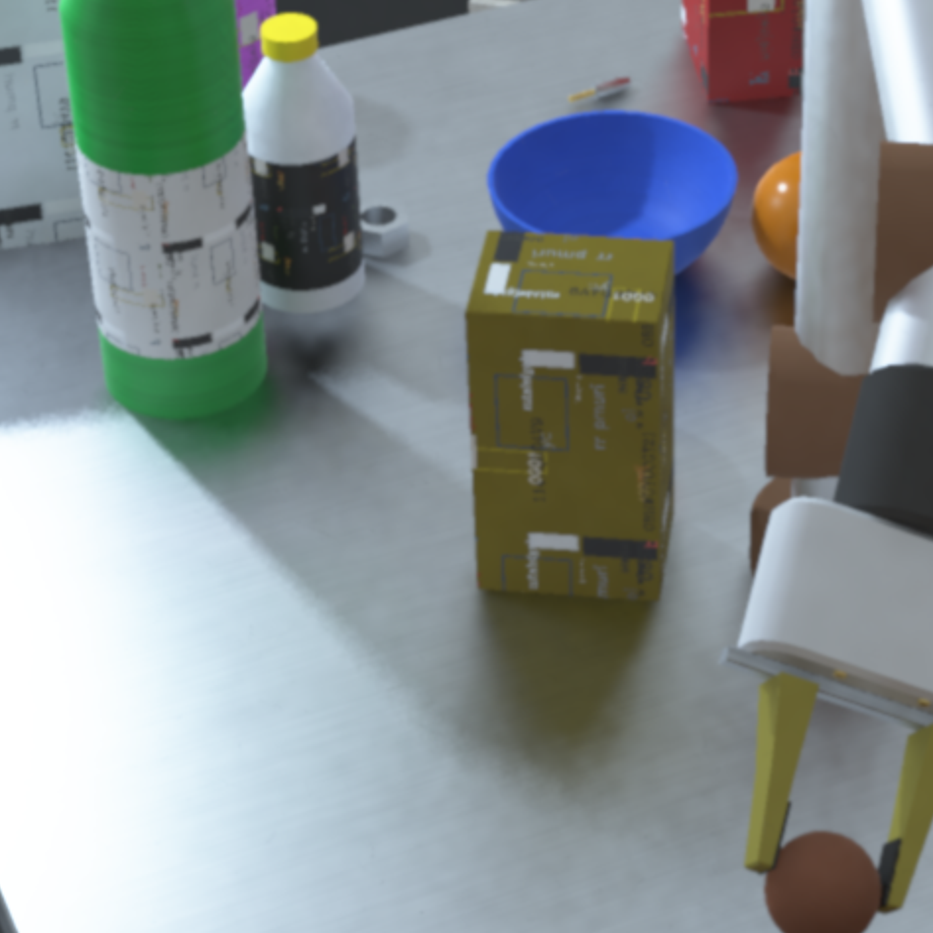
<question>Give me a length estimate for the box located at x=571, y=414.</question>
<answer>182 mm</answer>
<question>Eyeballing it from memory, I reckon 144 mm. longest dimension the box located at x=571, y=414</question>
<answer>182 mm</answer>
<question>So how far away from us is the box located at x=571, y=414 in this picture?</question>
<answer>1520 mm</answer>
